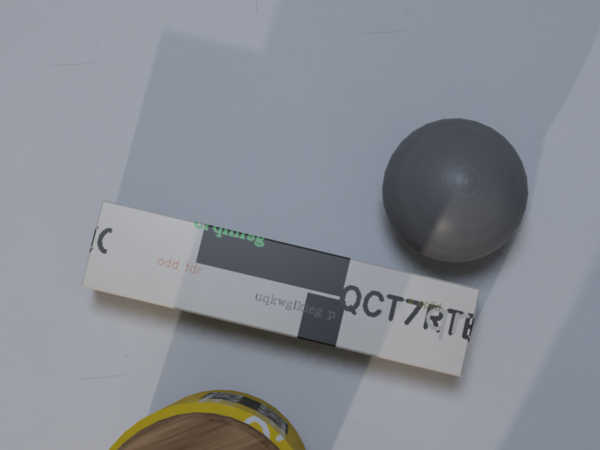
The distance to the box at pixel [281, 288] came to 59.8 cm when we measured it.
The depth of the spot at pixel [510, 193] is 57.8 cm.
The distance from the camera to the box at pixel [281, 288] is 59.8 cm.
